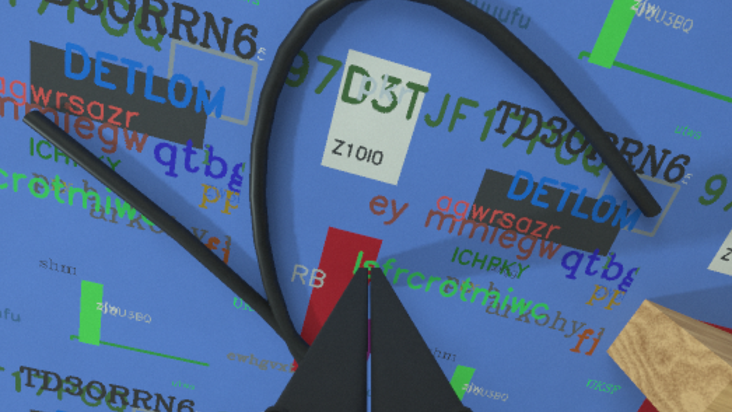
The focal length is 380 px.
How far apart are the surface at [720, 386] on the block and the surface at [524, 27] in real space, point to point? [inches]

approximately 5.5 inches

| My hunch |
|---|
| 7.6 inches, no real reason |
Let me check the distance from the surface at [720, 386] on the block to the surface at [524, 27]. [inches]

approximately 5.5 inches

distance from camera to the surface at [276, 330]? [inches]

approximately 6.5 inches

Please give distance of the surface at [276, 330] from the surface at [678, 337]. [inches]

approximately 6.4 inches

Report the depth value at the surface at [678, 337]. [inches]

approximately 5.8 inches

